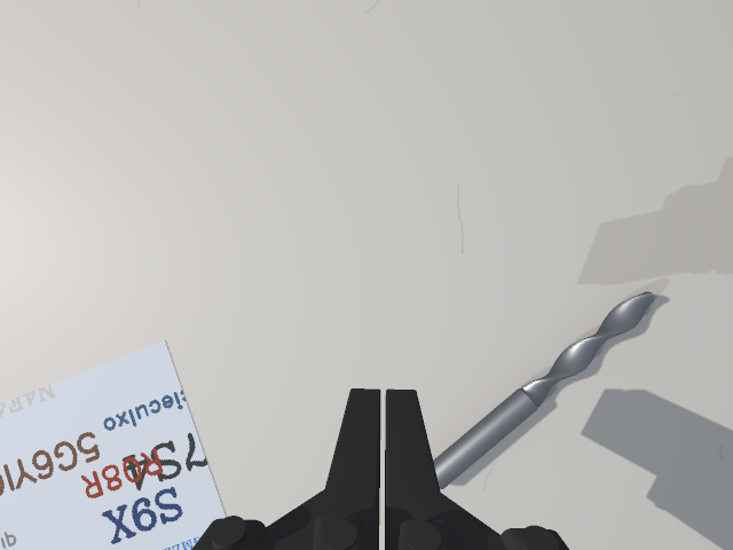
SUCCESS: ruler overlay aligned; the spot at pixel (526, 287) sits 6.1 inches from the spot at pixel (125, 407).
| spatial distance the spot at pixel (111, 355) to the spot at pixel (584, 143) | 7.6 inches |
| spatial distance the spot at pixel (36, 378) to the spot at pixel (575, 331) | 7.9 inches |
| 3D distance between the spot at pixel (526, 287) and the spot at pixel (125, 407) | 6.1 inches |
